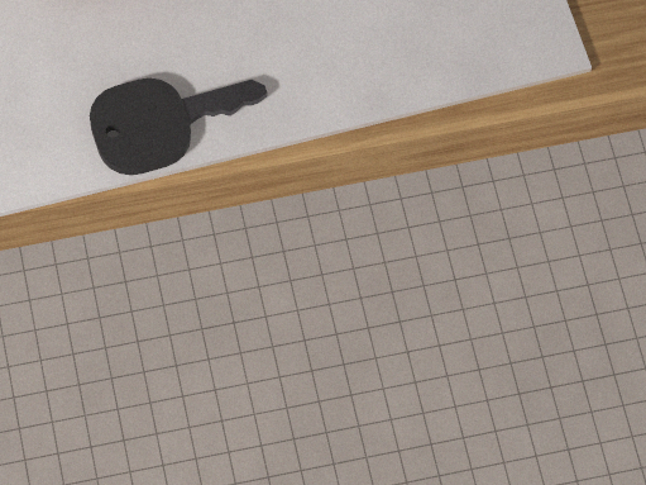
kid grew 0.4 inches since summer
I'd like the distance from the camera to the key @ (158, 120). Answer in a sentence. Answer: Seen from the camera, the key @ (158, 120) lies at a depth of 23.3 inches.
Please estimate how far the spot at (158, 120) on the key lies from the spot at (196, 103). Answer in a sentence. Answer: In the real scene, the spot at (158, 120) on the key and the spot at (196, 103) are separated by 0.5 inches, point to point.
